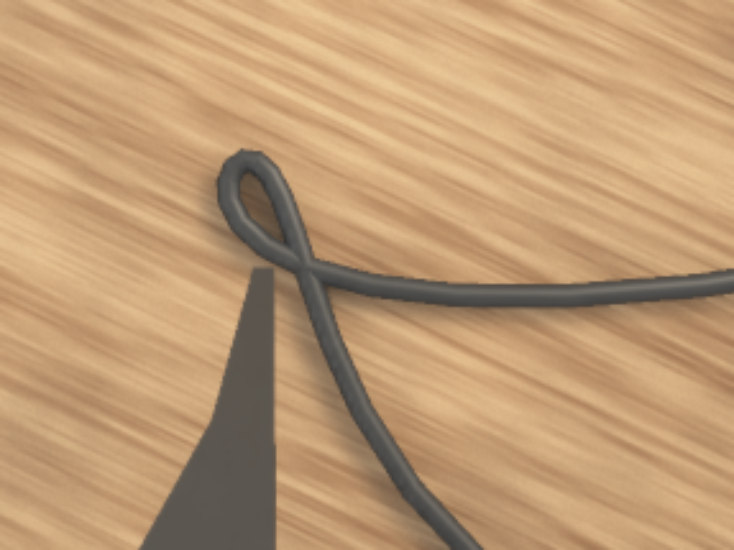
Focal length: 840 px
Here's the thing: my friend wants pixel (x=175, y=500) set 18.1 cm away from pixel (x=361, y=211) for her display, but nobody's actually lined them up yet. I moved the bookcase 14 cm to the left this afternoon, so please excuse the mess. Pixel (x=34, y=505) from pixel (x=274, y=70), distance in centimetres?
11.9

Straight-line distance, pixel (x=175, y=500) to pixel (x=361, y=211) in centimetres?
13

